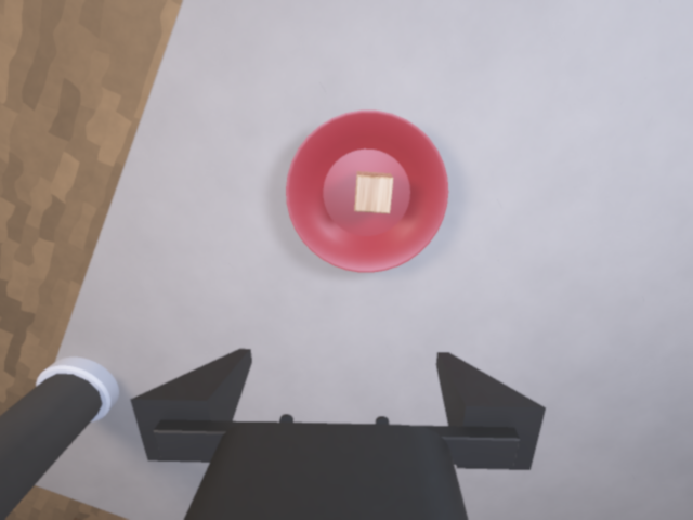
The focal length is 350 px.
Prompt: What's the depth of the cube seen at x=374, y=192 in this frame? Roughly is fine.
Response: The camera sees the cube seen at x=374, y=192 at a depth of 32 cm.

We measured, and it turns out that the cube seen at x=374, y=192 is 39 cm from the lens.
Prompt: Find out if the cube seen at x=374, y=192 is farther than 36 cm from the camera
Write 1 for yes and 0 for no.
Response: 1

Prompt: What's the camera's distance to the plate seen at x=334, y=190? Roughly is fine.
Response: The camera is separated from the plate seen at x=334, y=190 by 43 cm.

